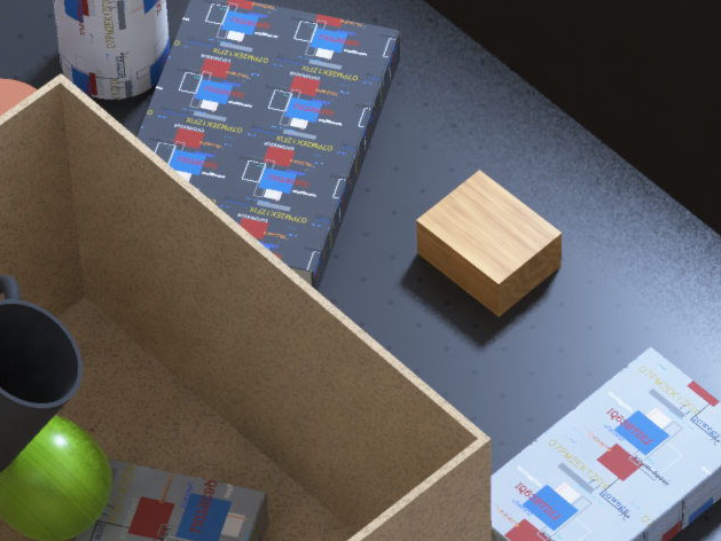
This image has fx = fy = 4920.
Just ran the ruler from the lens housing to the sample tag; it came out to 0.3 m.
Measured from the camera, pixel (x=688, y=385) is 3.1 m away.
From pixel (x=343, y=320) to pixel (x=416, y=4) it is 0.5 m.
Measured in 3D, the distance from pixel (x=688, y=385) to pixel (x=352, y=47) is 0.4 m.
